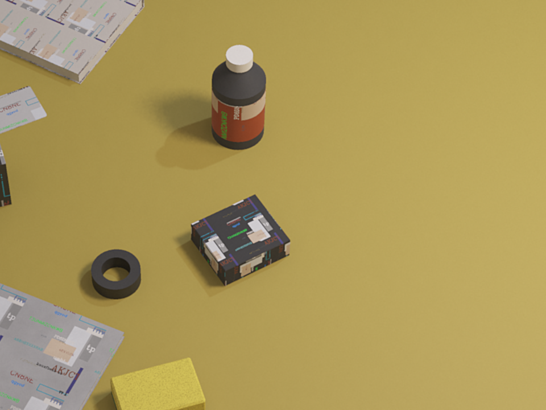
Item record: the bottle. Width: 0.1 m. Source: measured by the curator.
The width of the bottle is 0.1 m.
